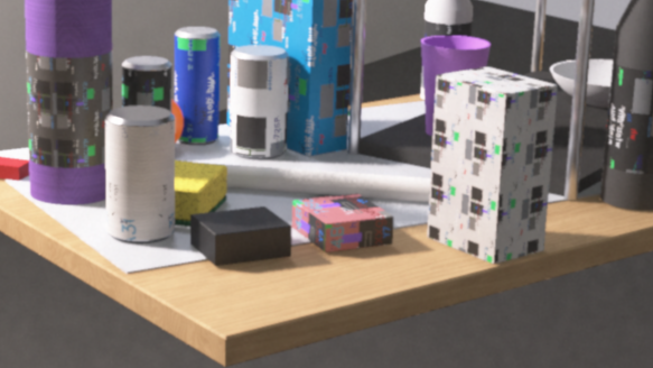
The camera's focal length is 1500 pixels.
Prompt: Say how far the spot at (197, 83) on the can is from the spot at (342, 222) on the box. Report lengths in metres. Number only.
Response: 0.39

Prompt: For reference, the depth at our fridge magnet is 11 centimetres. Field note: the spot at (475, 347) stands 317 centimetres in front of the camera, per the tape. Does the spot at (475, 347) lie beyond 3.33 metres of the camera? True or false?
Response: false

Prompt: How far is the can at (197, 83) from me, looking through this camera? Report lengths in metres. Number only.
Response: 1.6

